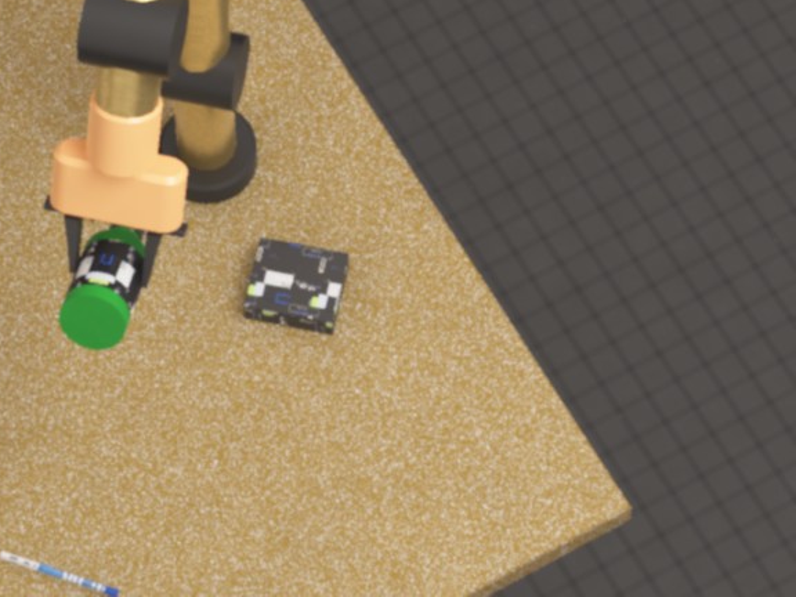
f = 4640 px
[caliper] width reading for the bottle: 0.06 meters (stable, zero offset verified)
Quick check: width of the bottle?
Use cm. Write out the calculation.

Actual size ~ 6.0 cm (your figure)
So the width is 6.0 cm.
